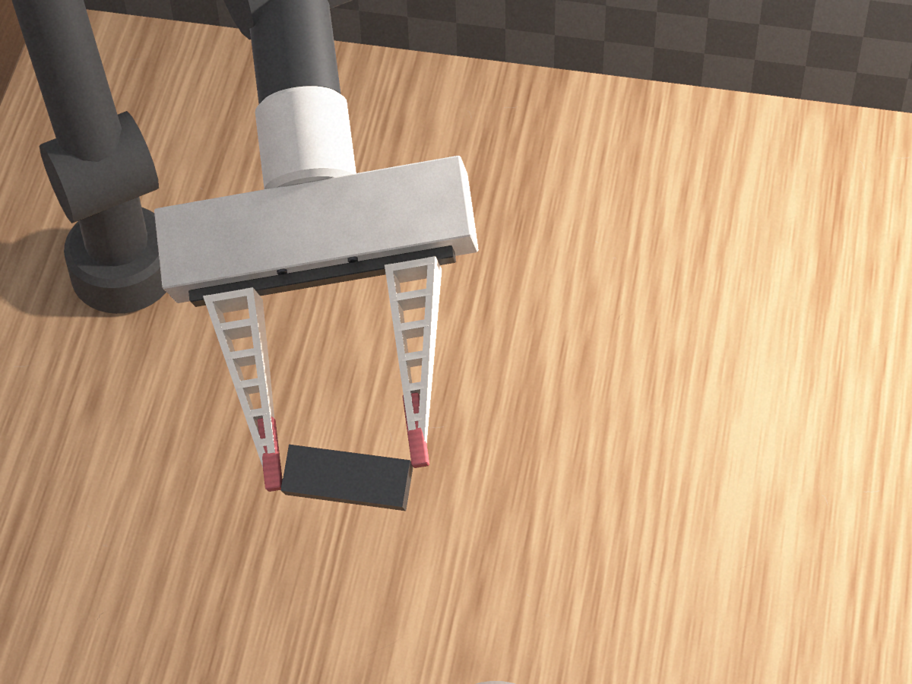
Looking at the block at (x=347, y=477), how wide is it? 2.3 cm.
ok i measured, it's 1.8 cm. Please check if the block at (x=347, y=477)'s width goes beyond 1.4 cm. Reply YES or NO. YES.
